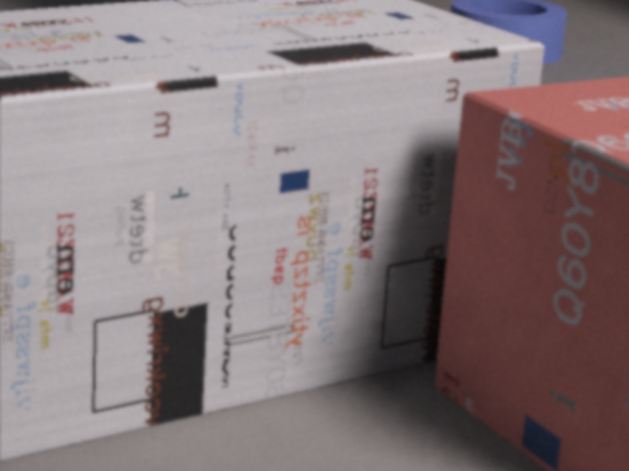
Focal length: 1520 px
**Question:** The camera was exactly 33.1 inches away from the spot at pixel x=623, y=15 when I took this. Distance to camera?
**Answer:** 33.1 inches

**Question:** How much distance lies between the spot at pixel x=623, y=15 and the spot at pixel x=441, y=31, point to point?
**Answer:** 18.7 inches

